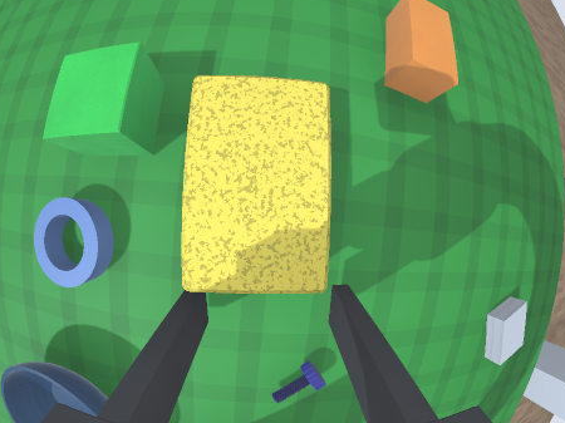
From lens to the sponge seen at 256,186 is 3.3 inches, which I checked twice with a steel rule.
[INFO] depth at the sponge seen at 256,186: 3.3 inches
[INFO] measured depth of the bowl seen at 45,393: 3.4 inches
